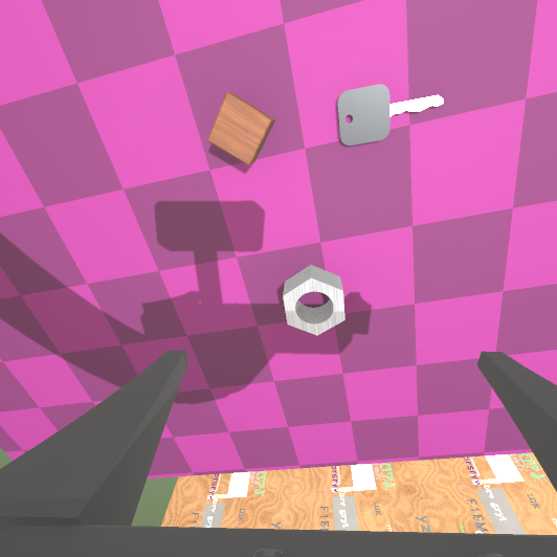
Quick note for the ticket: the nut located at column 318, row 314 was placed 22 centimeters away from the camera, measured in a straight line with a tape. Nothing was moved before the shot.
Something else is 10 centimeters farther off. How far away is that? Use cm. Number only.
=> 32
